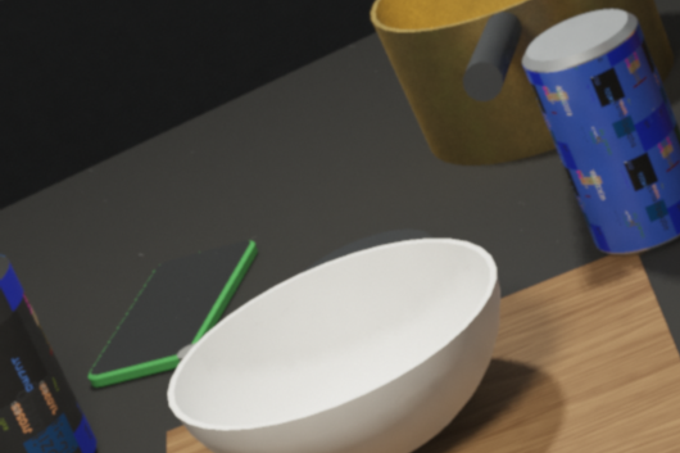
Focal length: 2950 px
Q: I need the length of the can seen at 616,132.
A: It's about 0.13 metres long.
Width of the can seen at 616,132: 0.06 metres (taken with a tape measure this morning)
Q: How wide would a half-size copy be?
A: Going by the figure you gave, it's 0.03 metres.
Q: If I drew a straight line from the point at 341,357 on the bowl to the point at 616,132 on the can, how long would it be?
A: 0.18 metres
